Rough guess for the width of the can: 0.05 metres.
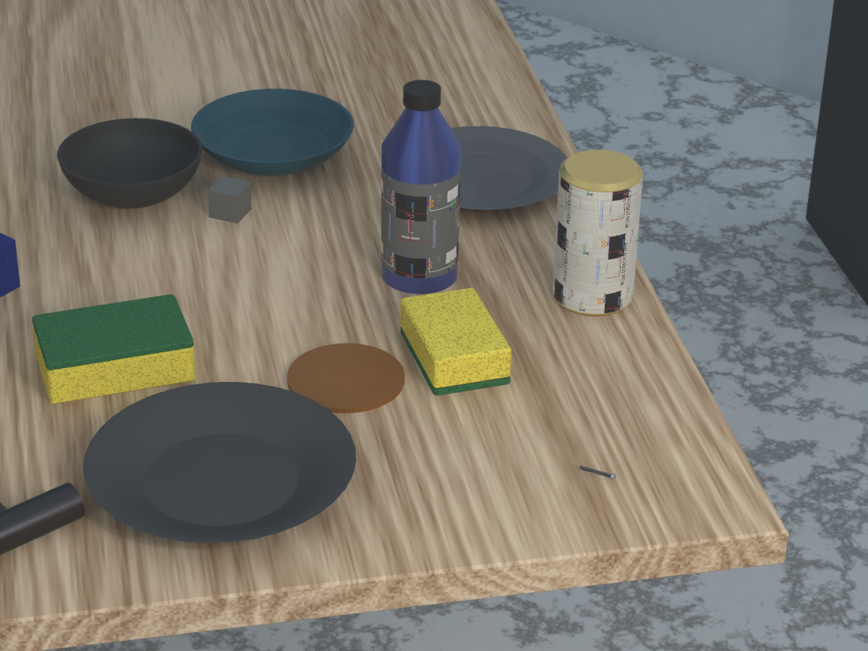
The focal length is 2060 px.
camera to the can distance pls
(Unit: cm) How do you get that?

Physical size ≈ 6.4 cm
Edges: (556, 230), (637, 235)
Apparent size = sqrt((637 - 556)^2 + (235 - 230)^2) = 81 px
Depth = focal length * physical size / apparent size = 2060 * 6.4 / 81 = 162.8 cm
